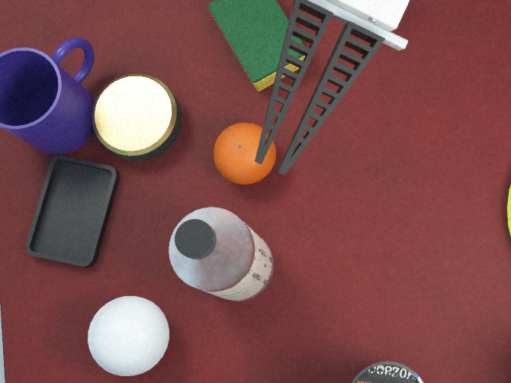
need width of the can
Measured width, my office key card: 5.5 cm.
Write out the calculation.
Depth ≈ 89.0 cm
Edges: (105, 86), (168, 149)
Size in pixels = √((168 − 105)² + (149 − 86)²) = 89 px
Focal length ≈ 890 px
Physical size = depth × size in pixels / focal length = 89.0 × 89 / 890 = 8.9 cm
